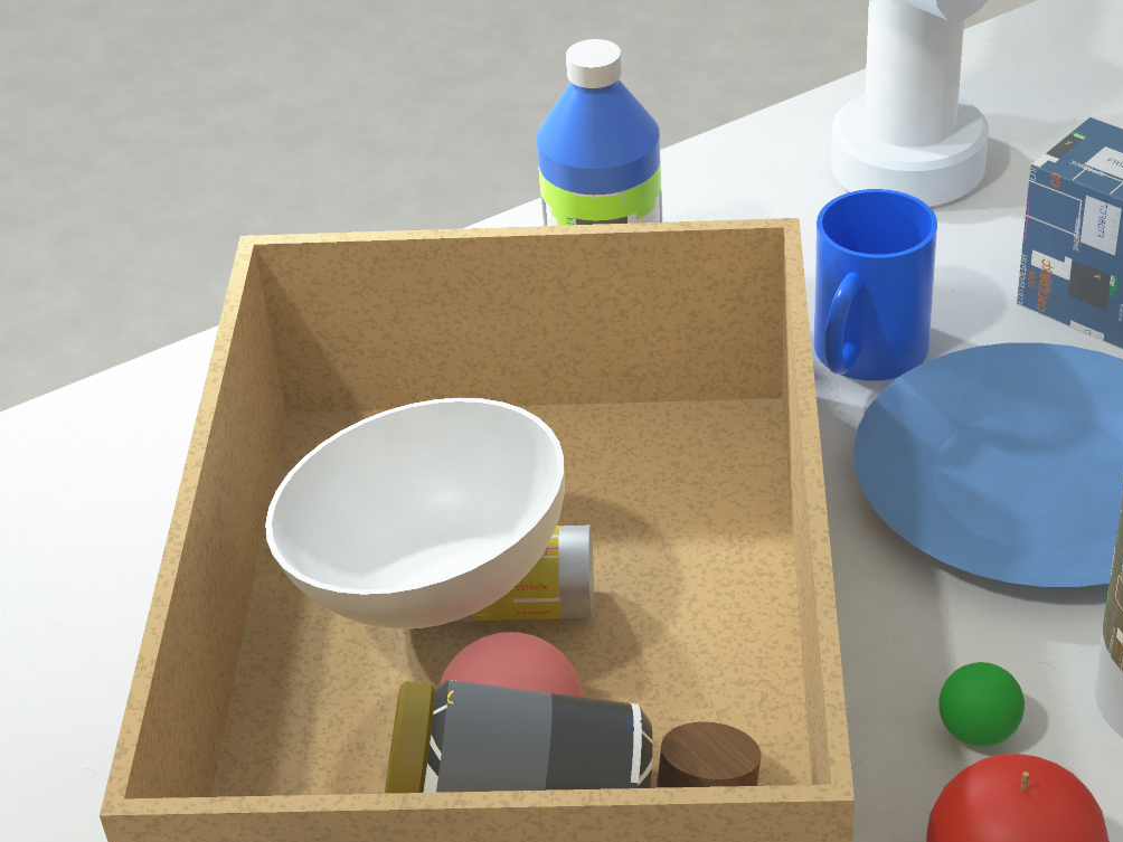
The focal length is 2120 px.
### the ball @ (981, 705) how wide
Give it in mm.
Approx. 39 mm

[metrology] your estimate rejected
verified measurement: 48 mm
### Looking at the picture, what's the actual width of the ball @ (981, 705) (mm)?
48 mm

